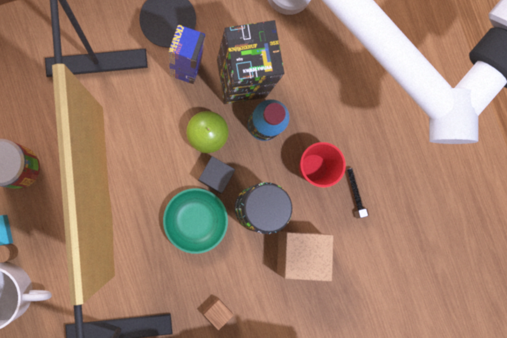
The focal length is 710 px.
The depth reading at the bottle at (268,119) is 100 centimeters.
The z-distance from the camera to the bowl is 110.2 centimeters.
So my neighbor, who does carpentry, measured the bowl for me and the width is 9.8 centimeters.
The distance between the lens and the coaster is 113.9 centimeters.
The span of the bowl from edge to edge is 9.8 centimeters.
